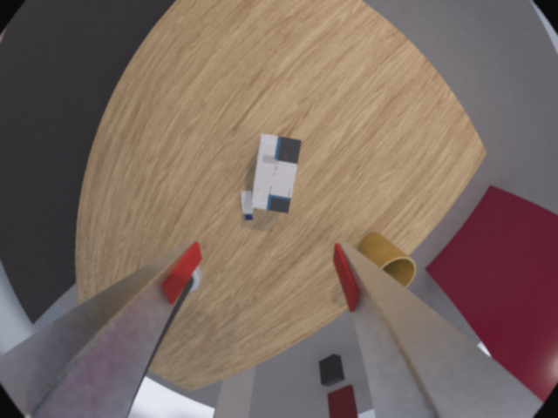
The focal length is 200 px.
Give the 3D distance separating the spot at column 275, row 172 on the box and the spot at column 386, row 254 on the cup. 18.6 cm.
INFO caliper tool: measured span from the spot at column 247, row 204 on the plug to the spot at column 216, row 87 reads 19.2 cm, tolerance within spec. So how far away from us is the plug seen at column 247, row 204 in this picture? 31.7 cm.
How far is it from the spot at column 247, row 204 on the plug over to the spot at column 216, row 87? 19.2 cm.
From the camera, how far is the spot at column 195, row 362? 52.5 cm.
